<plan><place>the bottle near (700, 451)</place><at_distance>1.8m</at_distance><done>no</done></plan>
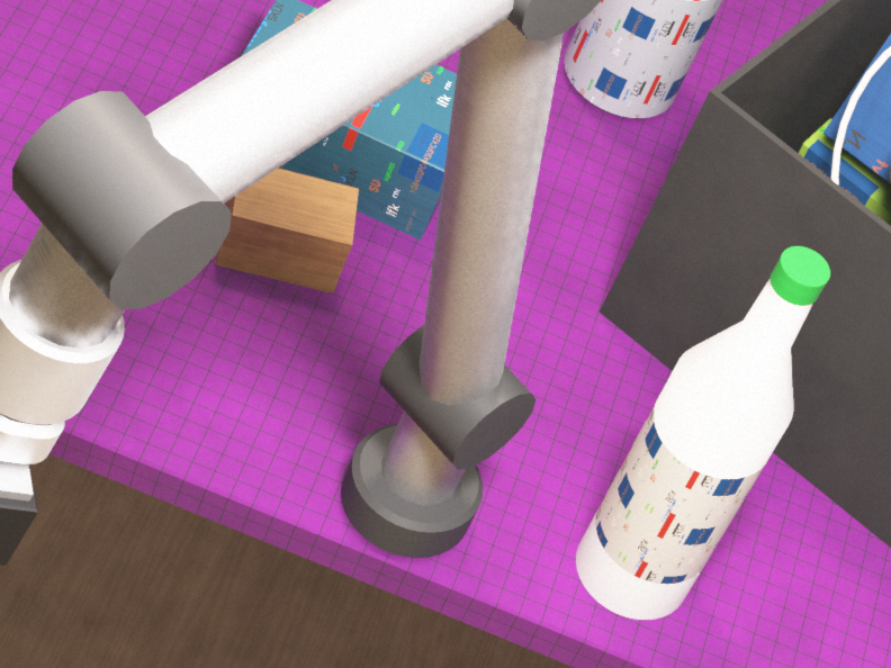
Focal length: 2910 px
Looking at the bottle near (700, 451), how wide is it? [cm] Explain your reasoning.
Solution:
Depth ≈ 173.1 cm
Edge pixels: (657, 401), (766, 460)
Apparent size = √((766 − 657)² + (460 − 401)²) = 124 px
Actual size = depth × apparent size / focal length = 173.1 × 124 / 2910 = 7.4 cm
